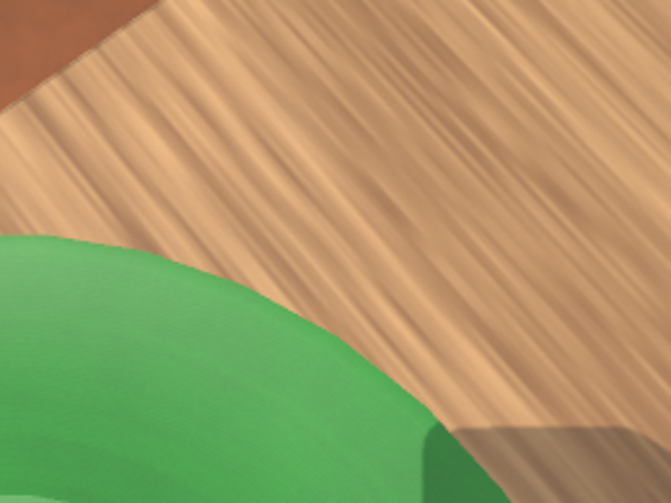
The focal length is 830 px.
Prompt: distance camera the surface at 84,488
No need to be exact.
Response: Around 15 centimeters.

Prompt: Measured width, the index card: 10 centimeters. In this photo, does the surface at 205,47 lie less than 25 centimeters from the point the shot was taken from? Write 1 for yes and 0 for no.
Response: 1

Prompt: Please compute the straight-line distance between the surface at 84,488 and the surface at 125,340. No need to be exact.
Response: Around 3 centimeters.

